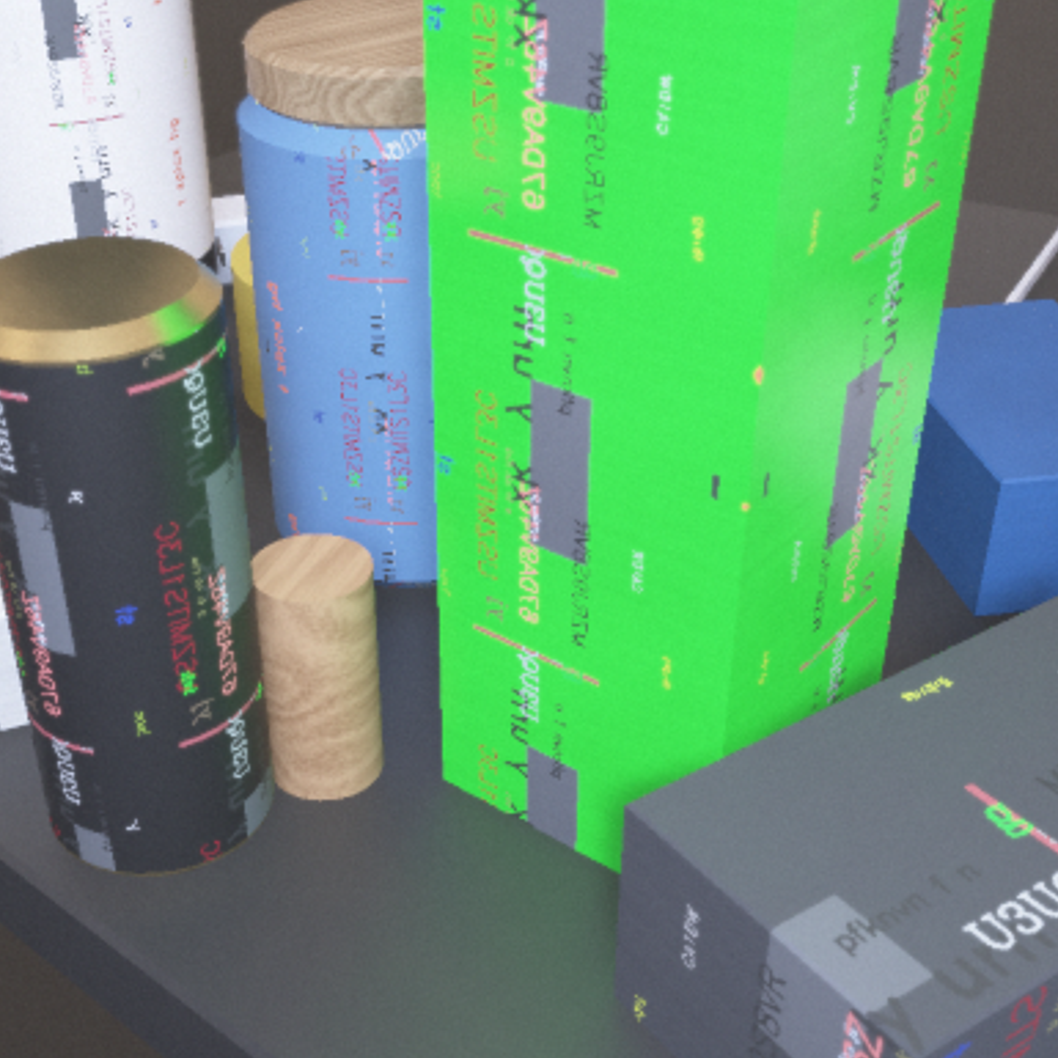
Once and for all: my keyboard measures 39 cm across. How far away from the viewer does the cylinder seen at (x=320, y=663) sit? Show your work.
Physical size ≈ 2.6 cm
Edge pixels: (265, 670), (377, 662)
Size in pixels = √((377 − 265)² + (670 − 662)²) = 112 px
Focal length ≈ 1610 px
Depth = focal length × physical size / size in pixels = 1610 × 2.6 / 112 = 37.4 cm
